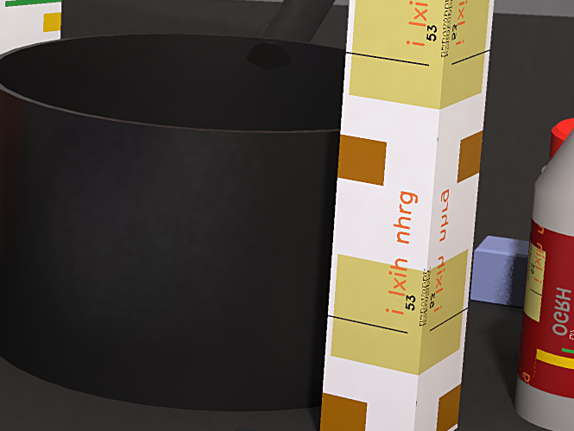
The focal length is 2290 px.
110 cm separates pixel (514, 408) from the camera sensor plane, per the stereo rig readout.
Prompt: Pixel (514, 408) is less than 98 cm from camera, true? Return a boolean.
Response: false

